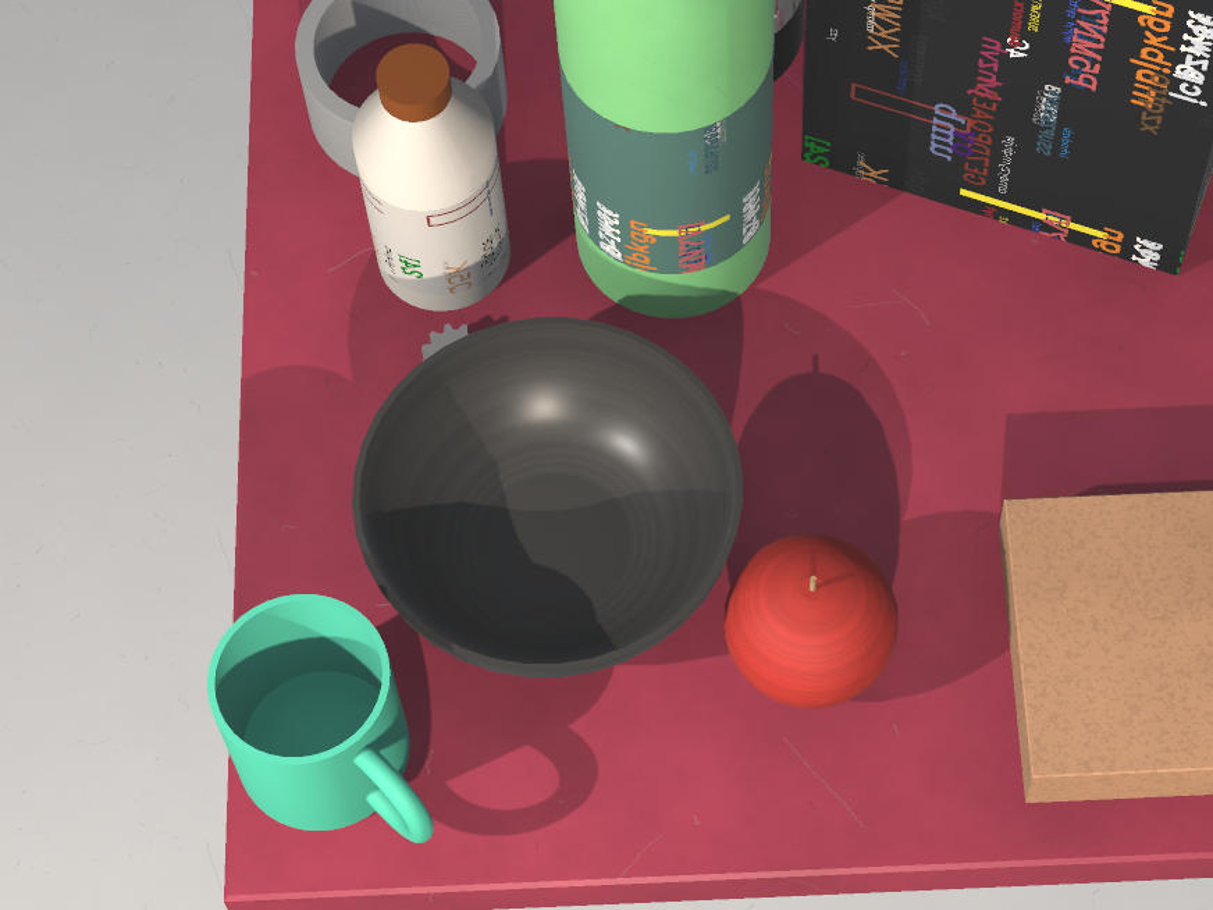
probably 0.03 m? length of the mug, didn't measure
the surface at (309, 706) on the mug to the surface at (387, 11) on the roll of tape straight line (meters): 0.34
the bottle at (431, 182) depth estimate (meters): 1.25
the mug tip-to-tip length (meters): 0.1
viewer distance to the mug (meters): 1.26
